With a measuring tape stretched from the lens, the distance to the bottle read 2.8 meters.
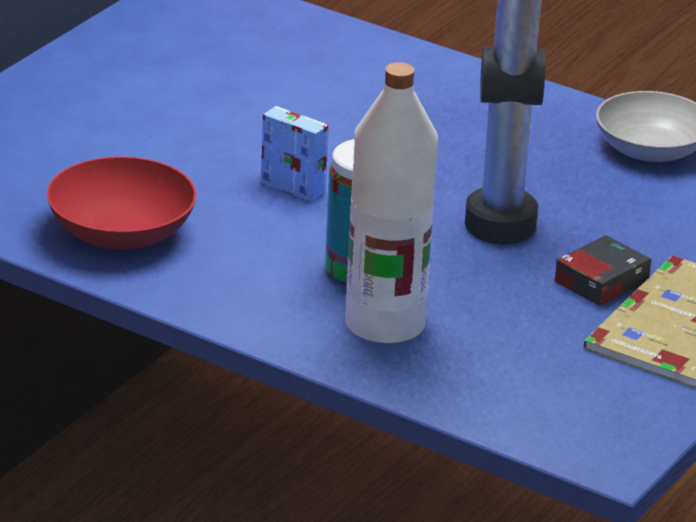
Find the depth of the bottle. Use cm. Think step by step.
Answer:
Distance ≈ 280.0 cm, as given
So the depth is 280.0 cm.
